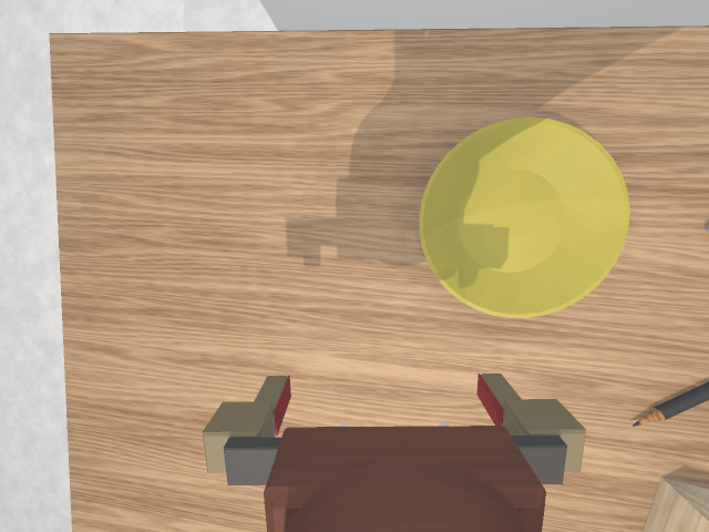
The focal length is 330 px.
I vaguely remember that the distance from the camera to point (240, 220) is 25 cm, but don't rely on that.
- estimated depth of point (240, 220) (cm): 28
